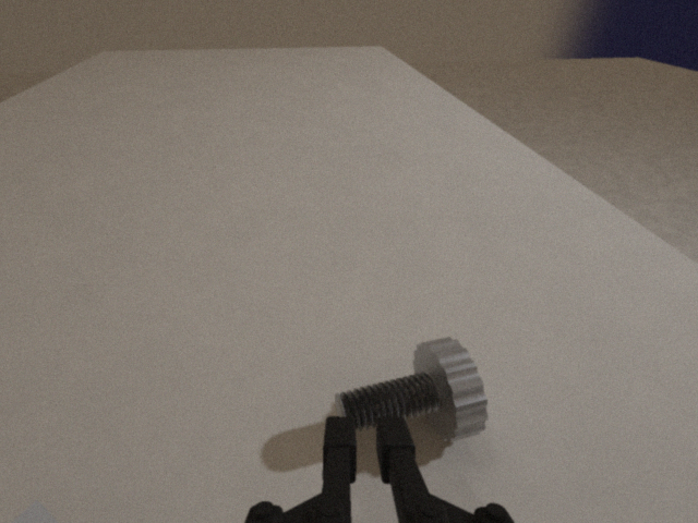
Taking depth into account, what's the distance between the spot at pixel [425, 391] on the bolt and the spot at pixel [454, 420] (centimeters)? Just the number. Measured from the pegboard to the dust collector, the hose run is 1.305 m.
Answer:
1.8
